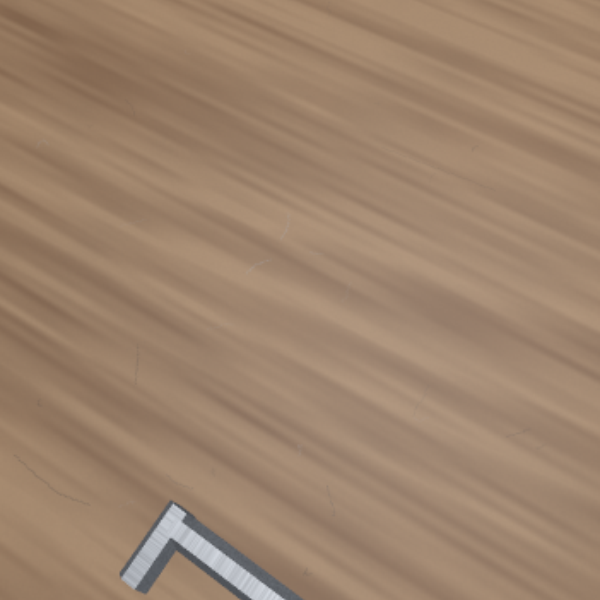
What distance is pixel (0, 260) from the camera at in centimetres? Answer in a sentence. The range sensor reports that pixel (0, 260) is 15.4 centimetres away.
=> That's given as 15.4 centimetres.
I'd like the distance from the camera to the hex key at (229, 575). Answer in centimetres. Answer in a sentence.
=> The camera is 12.4 centimetres from the hex key at (229, 575).
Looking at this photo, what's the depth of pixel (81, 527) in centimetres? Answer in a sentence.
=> It's 13.4 centimetres away.
